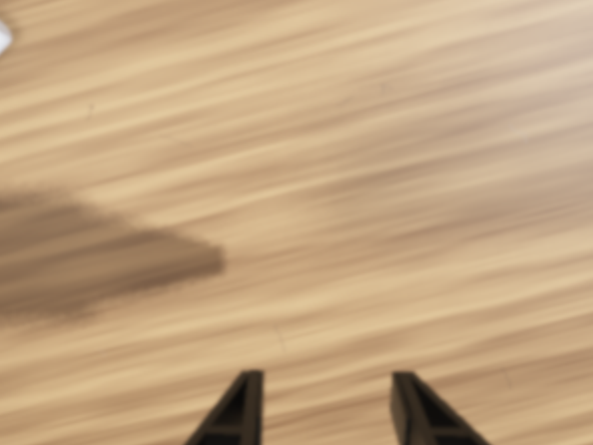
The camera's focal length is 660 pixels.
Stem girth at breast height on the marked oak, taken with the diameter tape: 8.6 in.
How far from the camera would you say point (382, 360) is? 8.5 in
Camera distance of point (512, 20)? 7.2 in
